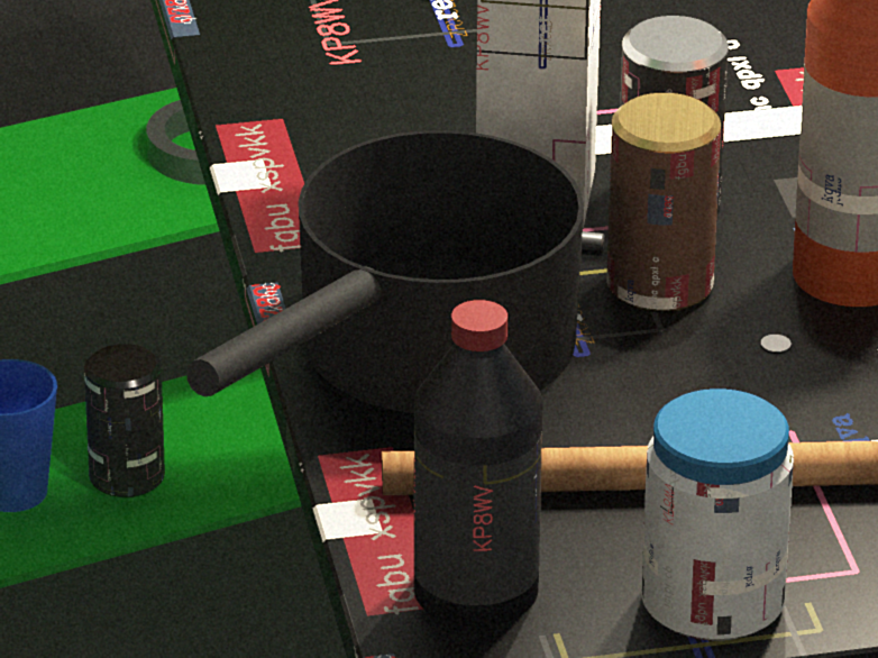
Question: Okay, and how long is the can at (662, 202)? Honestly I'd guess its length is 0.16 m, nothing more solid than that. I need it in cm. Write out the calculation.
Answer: Distance ≈ 271.1 cm
Edge pixels: (660, 311), (667, 94)
Apparent span = sqrt((667 - 660)^2 + (311 - 94)^2) = 217 px
Focal length ≈ 4450 px
Physical span = distance * apparent span / focal length = 271.1 * 217 / 4450 = 13.2 cm
